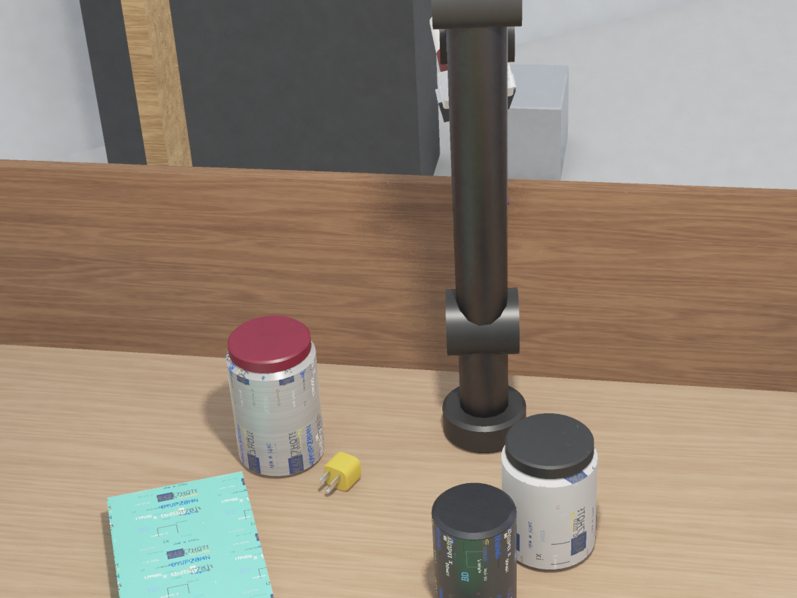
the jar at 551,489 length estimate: 14 centimetres
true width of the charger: 4 centimetres
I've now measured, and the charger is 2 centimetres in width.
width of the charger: 2 centimetres
